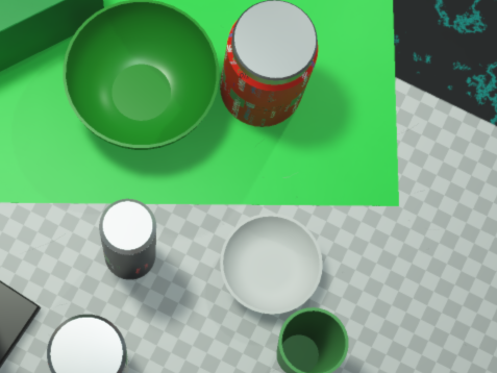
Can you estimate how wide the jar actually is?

0.085 meters

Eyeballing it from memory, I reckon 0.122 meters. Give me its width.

0.085 meters

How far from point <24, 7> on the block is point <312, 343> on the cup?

0.444 meters

